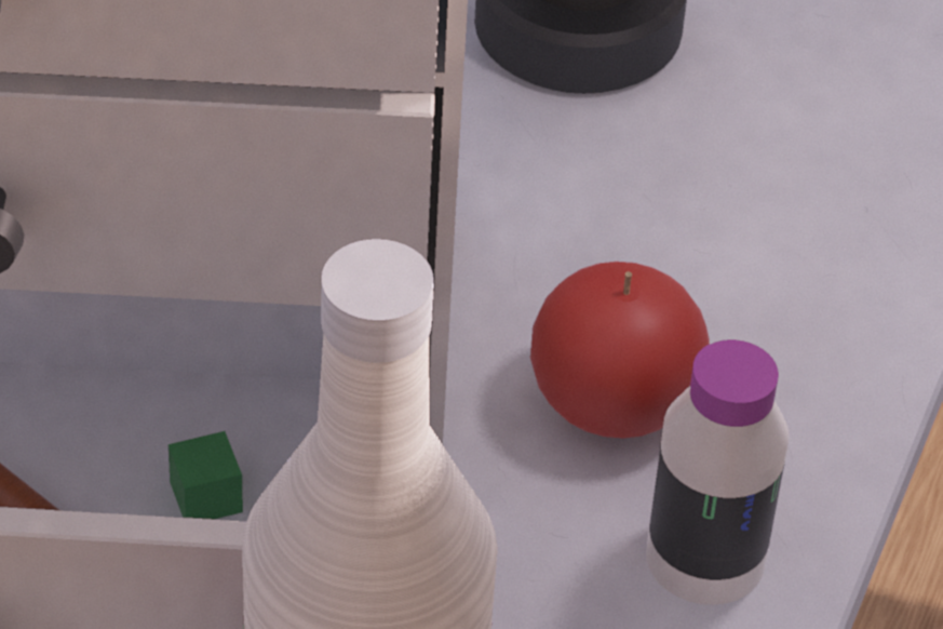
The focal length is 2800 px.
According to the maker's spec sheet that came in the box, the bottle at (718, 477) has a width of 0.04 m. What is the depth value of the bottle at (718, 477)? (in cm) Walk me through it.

Real size = 4.0 cm (as stated)
Endpoints: (658, 461), (780, 482)
Size in the image = √((780 − 658)² + (482 − 461)²) = 124 px
Distance from the camera = focal length × real size / size in the image = 2800 × 4.0 / 124 = 90.3 cm
